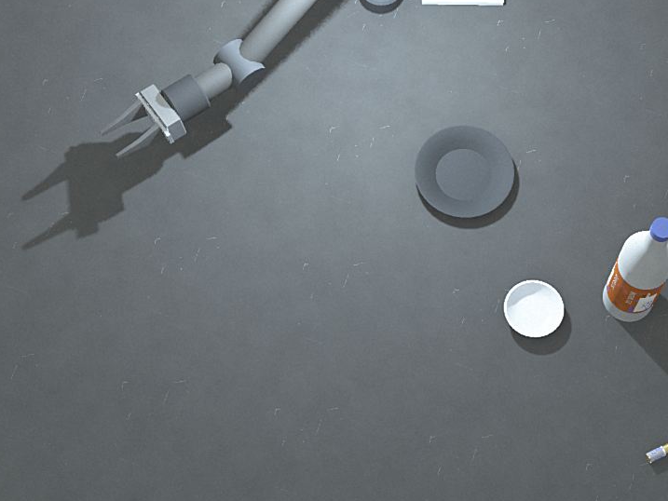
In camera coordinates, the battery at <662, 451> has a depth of 2.7 meters.
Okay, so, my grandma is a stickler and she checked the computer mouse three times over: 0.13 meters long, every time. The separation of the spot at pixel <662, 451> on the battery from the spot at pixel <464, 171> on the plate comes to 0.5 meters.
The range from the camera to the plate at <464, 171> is 2.7 meters.
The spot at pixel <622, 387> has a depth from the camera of 2.6 meters.
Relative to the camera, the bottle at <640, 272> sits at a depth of 2.4 meters.
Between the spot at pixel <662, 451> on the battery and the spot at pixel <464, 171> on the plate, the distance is 0.5 meters.
